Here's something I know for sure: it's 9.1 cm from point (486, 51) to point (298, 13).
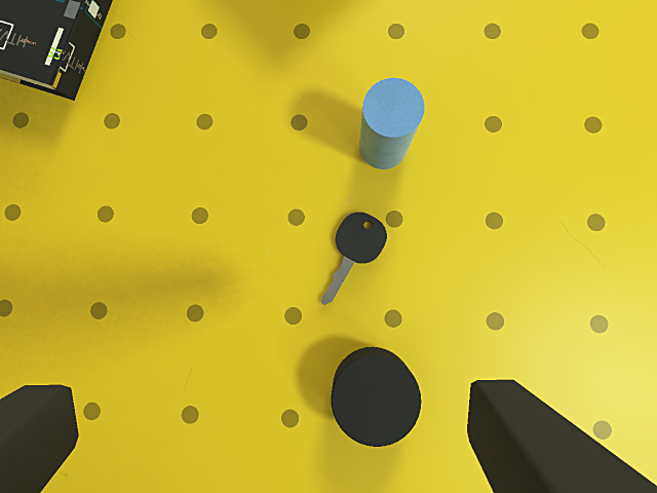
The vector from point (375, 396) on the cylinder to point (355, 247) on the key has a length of 6.4 cm.
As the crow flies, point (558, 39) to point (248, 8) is 14.7 cm.
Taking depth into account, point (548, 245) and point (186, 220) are 16.5 cm apart.
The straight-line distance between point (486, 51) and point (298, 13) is 9.1 cm.
